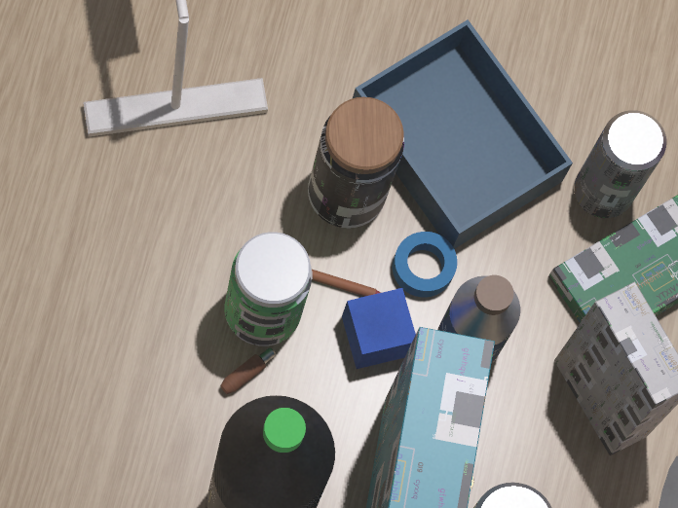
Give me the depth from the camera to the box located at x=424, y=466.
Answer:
about 1.88m
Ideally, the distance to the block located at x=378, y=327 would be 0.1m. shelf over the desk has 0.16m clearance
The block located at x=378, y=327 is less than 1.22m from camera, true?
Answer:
no
